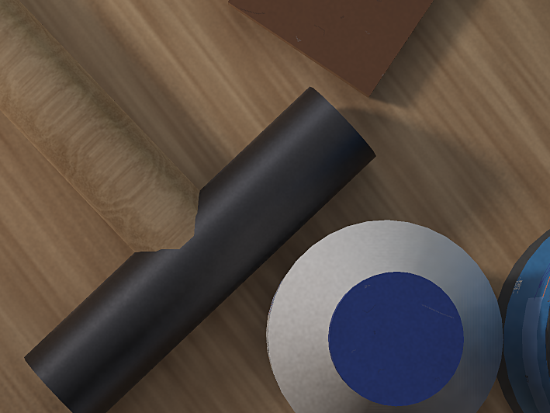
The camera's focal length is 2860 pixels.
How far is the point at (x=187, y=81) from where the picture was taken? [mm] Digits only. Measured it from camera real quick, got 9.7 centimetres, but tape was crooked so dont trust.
814
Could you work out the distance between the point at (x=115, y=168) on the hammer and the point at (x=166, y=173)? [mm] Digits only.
14
